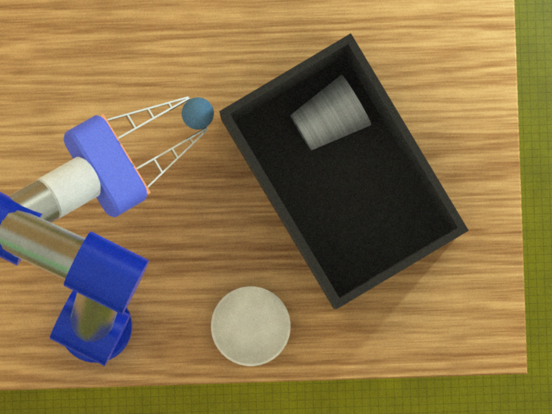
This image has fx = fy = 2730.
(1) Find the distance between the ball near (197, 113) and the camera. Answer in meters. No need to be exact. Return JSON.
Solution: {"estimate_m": 3.6}
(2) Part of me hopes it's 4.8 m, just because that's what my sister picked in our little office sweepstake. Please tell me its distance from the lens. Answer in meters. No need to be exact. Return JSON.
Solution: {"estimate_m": 3.6}
